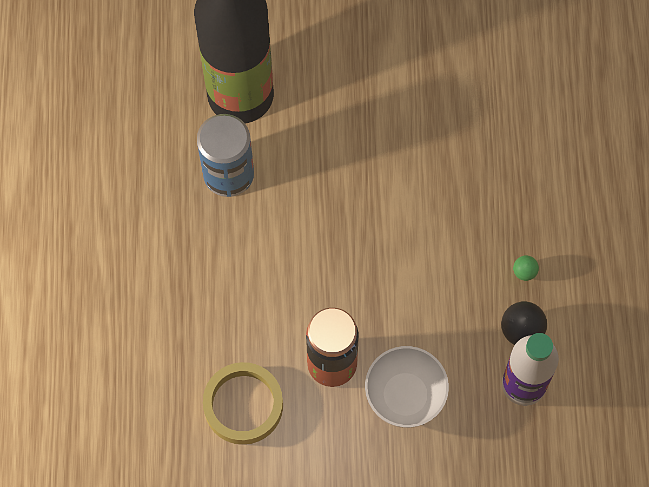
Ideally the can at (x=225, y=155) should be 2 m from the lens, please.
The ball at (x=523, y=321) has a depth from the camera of 2.1 m.
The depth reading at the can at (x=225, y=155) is 2.1 m.
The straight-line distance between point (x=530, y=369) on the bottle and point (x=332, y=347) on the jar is 0.2 m.
